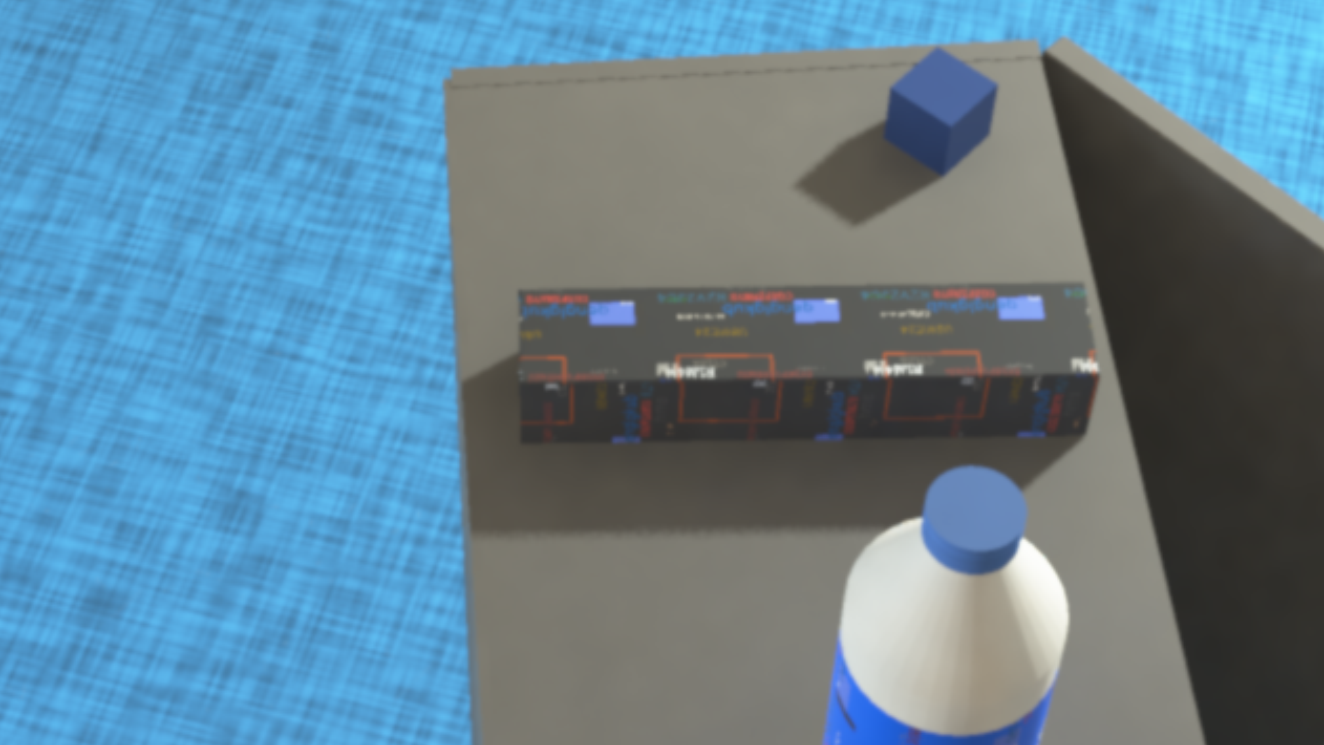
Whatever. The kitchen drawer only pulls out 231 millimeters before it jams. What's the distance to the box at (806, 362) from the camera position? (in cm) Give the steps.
Actual size ≈ 5.6 cm
Edges: (807, 285), (809, 436)
Size in the image = √((809 − 807)² + (436 − 285)²) = 151 px
Focal length ≈ 2910 px
Distance from the camera = focal length × actual size ÷ size in the image = 2910 × 5.6 ÷ 151 = 107.9 cm
